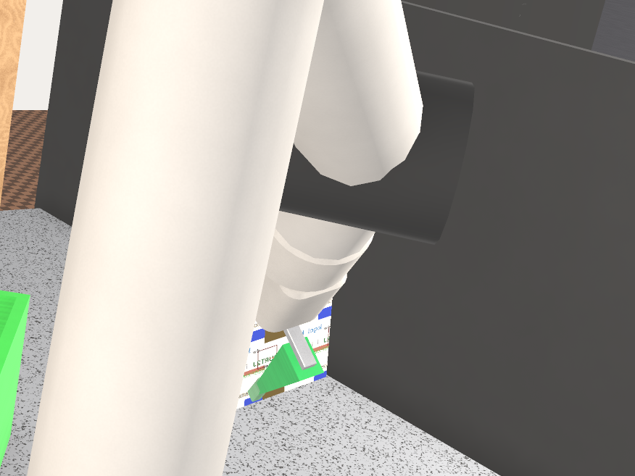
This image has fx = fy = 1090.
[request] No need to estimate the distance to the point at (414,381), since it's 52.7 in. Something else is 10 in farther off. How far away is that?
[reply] Going by the figure you gave, it's 62.7 in.
